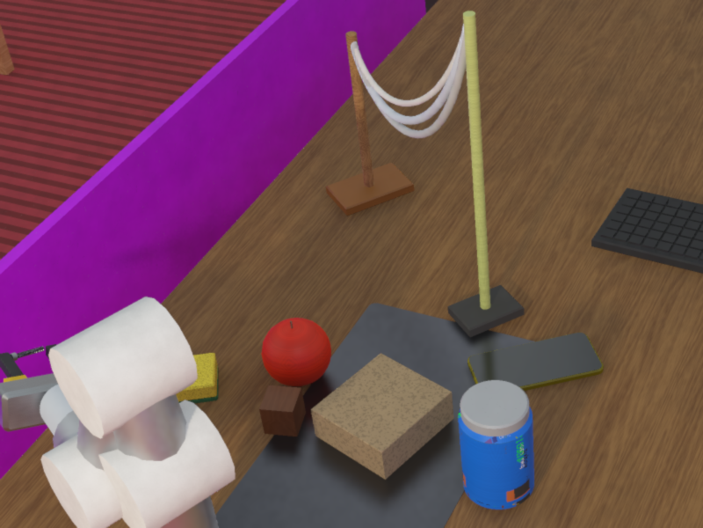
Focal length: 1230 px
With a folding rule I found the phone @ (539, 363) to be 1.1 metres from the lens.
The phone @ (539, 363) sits 1.1 metres from the camera.
